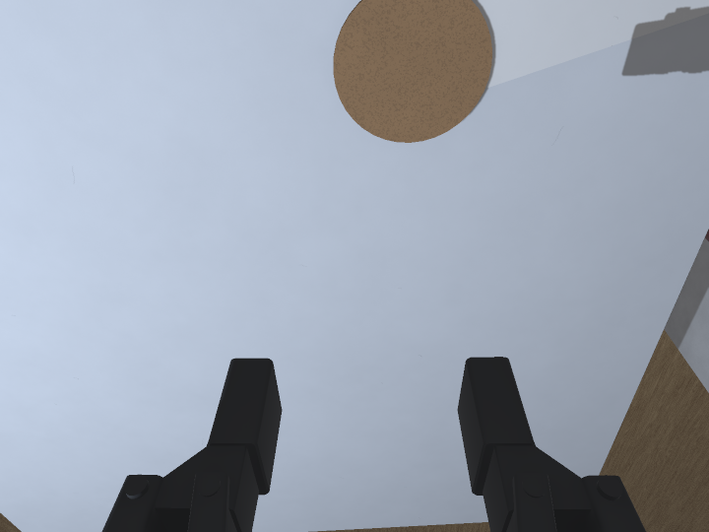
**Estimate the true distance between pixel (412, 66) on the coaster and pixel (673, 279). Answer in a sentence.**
Measured in 3D, the distance from pixel (412, 66) on the coaster to pixel (673, 279) is 12.1 inches.

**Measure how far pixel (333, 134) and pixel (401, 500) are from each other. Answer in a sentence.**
The vector from pixel (333, 134) to pixel (401, 500) has a length of 21.2 inches.

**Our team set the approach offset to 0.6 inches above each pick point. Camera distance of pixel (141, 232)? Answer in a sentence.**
The distance from the camera to pixel (141, 232) is 15.6 inches.

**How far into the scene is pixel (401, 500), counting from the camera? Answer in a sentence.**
The distance from the camera to pixel (401, 500) is 26.8 inches.

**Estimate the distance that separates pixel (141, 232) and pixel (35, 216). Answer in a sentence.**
The segment joining pixel (141, 232) and pixel (35, 216) has a length of 3.1 inches.

